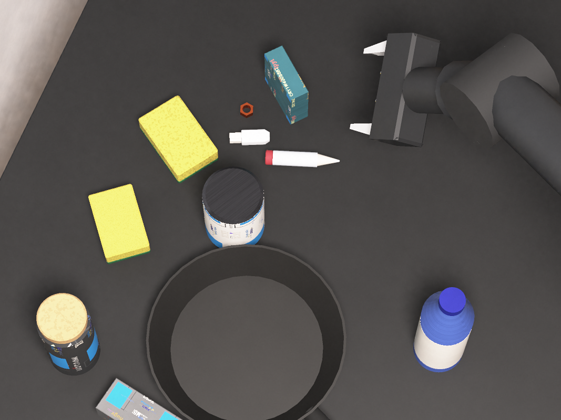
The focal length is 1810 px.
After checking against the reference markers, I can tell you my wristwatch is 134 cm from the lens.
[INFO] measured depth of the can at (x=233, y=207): 216 cm.
